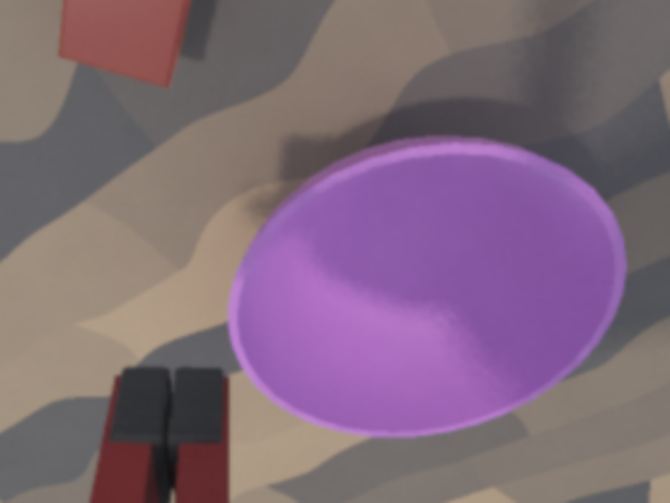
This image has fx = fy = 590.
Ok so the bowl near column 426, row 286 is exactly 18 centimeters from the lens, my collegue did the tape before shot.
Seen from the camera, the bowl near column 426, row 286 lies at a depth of 18 centimeters.
